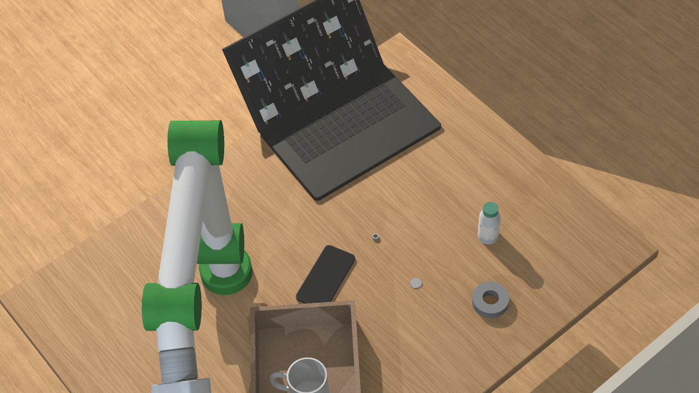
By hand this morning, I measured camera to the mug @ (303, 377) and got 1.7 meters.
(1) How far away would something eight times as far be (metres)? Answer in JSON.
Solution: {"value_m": 13.6}
